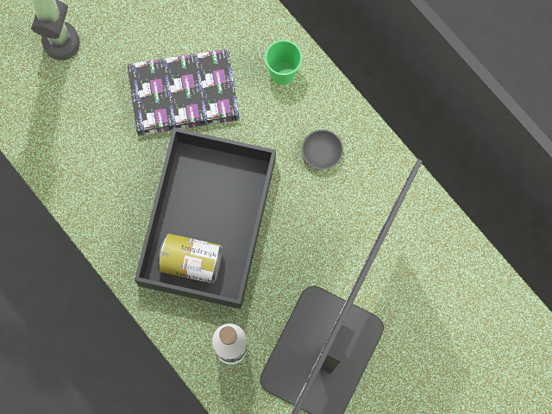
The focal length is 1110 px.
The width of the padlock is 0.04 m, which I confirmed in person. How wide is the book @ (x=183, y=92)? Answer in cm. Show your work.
Distance from the camera ≈ 216.2 cm
Edges: (132, 99), (233, 84)
Size in pixels = √((233 − 132)² + (99 − 84)²) = 102 px
Real size = distance from the camera × size in pixels / focal length = 216.2 × 102 / 1110 = 19.9 cm
